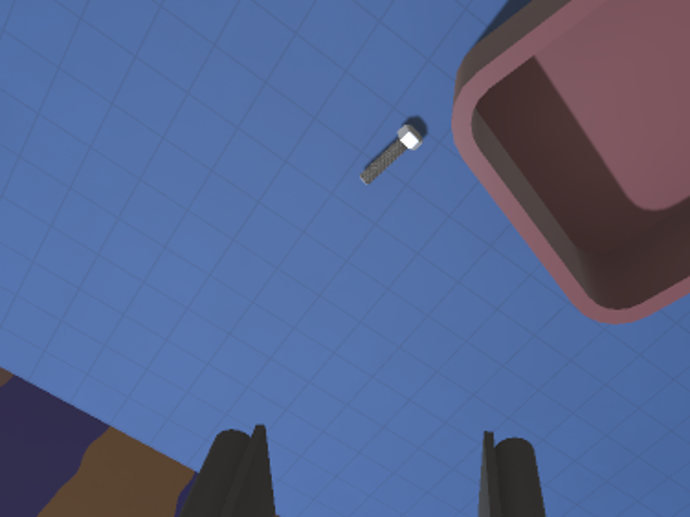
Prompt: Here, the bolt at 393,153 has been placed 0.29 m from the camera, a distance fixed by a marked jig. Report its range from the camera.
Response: 0.29 m

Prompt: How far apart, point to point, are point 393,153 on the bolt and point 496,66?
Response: 0.076 m

